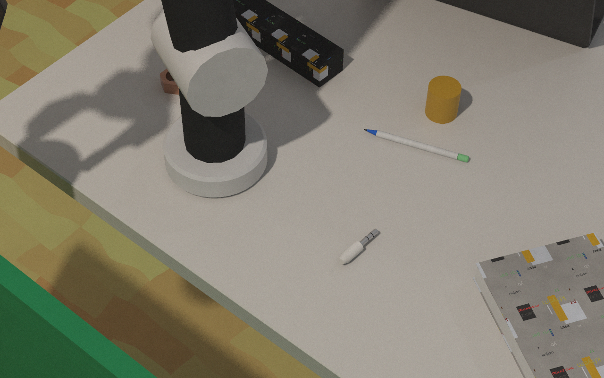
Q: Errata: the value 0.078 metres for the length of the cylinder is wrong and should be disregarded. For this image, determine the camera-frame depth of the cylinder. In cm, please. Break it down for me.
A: True size ~ 5.8 cm
Edge pixels: (439, 122), (446, 76)
Apparent size = sqrt((446 - 439)**2 + (122 - 76)**2) = 47 px
Focal length ~ 1070 px
Depth = focal length * true size / apparent size = 1070 * 5.8 / 47 = 132.0 cm
